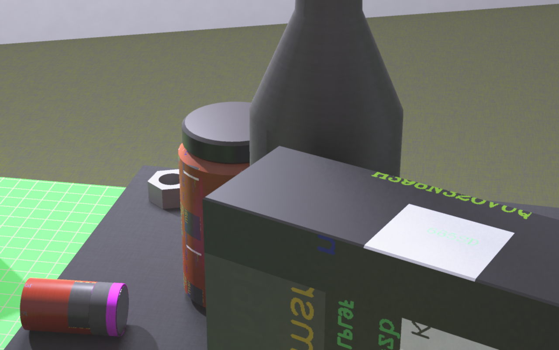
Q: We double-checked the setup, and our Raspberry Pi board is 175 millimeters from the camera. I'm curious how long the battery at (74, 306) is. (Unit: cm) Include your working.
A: Distance ~ 68.0 cm
Edge pixels: (20, 303), (128, 310)
Size in the image = sqrt((128 - 20)**2 + (310 - 303)**2) = 108 px
Focal length ~ 1090 px
Actual size = distance * size in the image / focal length = 68.0 * 108 / 1090 = 6.7 cm
